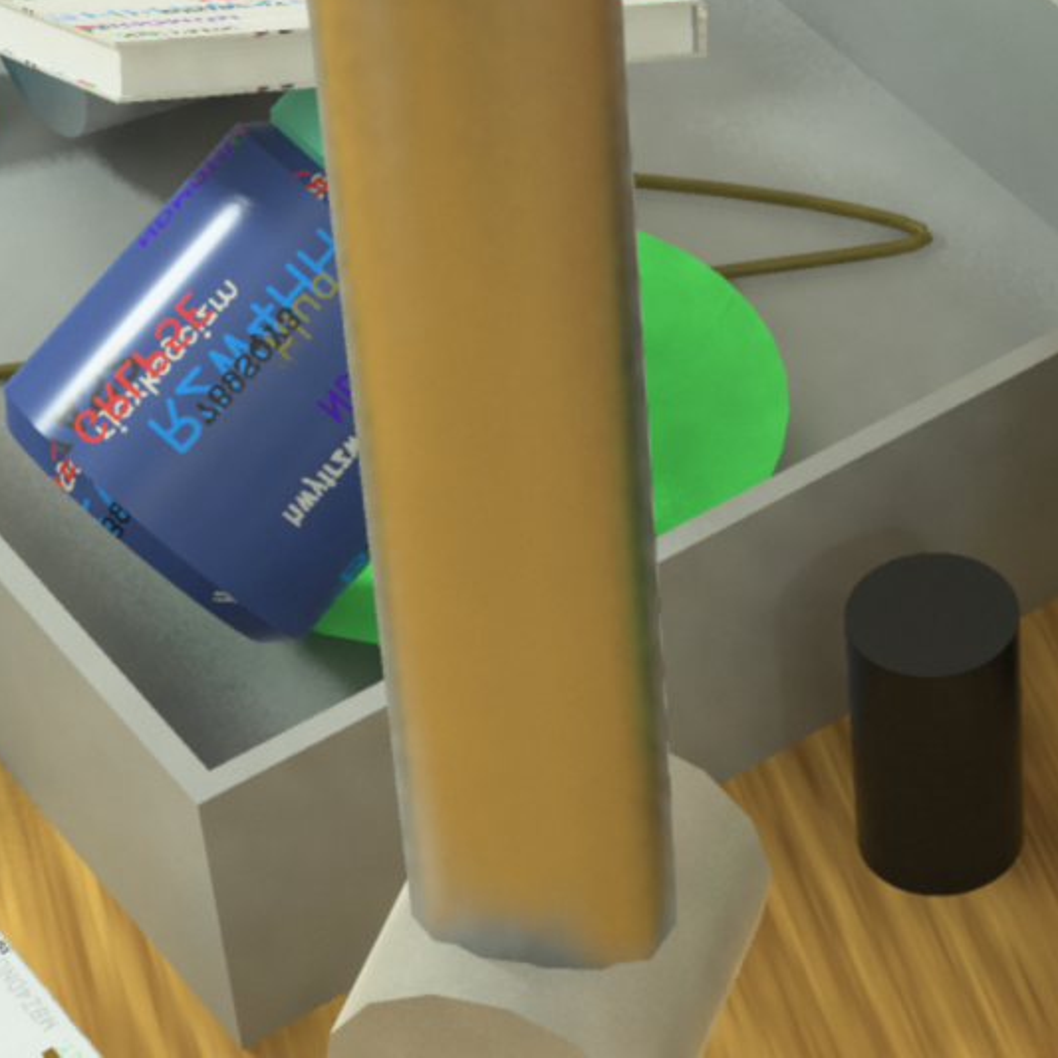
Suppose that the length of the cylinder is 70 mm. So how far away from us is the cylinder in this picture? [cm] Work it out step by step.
Real size ≈ 7.0 cm (as stated)
Edges: (929, 552), (941, 895)
Size in pixels = √((941 − 929)² + (895 − 552)²) = 343 px
Focal length ≈ 4930 px
Depth = focal length × real size ÷ size in pixels = 4930 × 7.0 ÷ 343 = 100.6 cm
